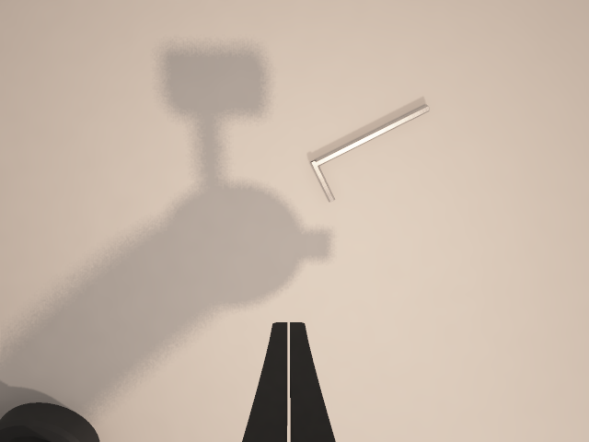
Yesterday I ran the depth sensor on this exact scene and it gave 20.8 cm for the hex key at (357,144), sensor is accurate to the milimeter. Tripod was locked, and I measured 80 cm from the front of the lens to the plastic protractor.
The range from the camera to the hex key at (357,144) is 20.8 cm.
